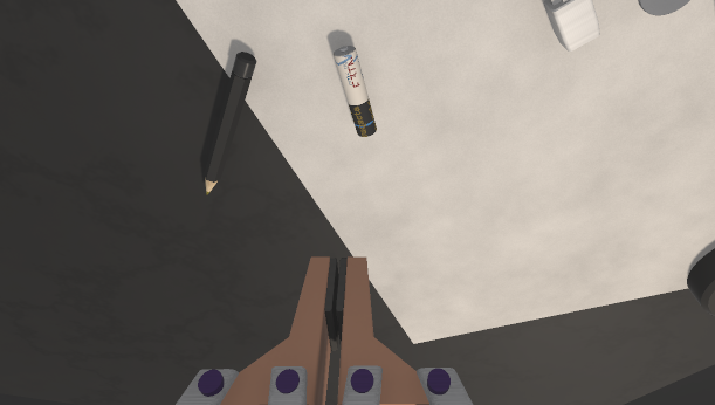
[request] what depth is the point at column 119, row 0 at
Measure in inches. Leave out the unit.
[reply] 6.6
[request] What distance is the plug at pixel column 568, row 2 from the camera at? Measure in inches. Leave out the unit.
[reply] 5.7
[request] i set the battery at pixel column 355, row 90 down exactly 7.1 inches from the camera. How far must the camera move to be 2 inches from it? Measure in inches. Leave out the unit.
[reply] 5.1
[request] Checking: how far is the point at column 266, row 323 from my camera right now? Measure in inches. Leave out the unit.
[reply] 13.8
